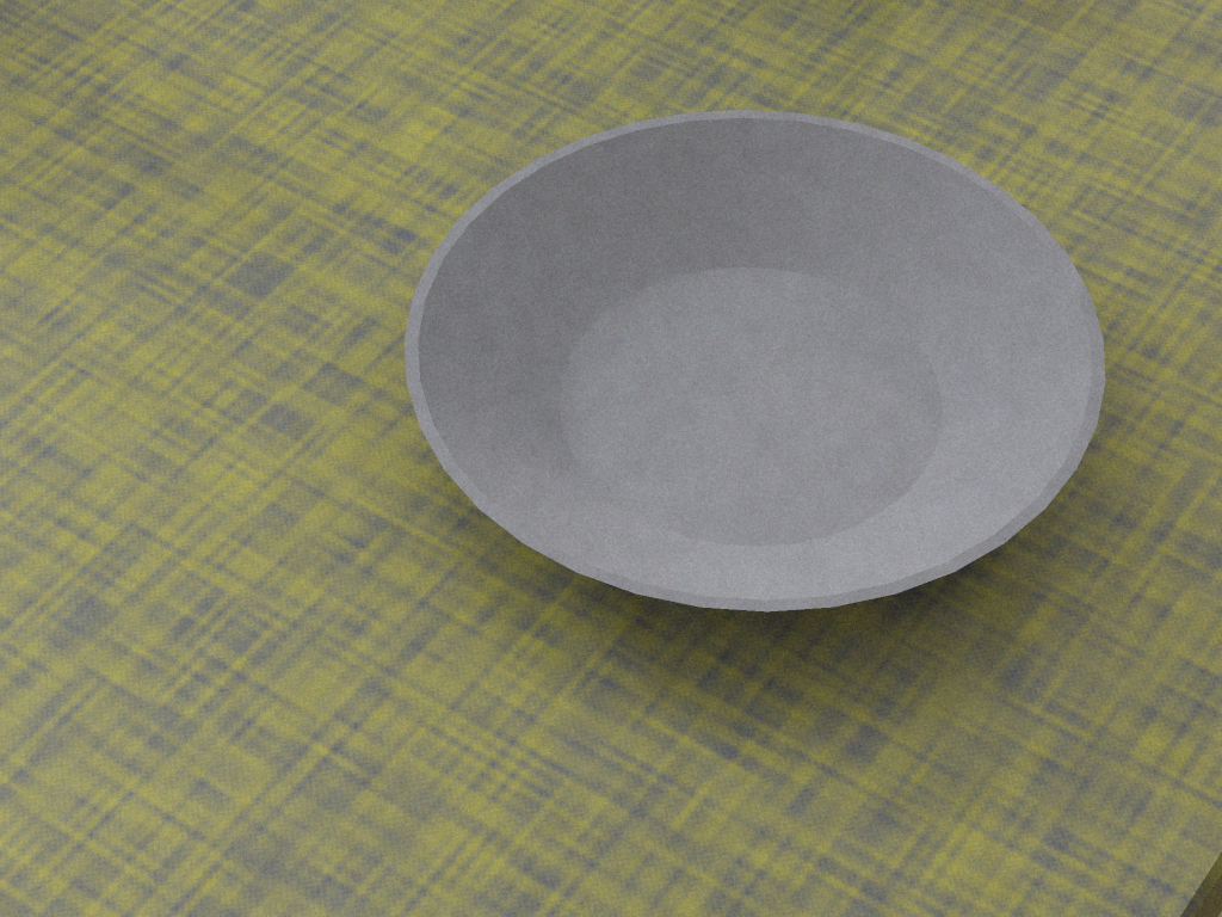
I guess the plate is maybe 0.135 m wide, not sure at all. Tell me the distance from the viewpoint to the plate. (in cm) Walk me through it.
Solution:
True span ≈ 15.3 cm
Edge pixels: (406, 360), (1104, 360)
Span in pixels = 1104 - 406 = 698 px
Focal length ≈ 2680 px
Depth = focal length * true span / span in pixels = 2680 * 15.3 / 698 = 58.7 cm
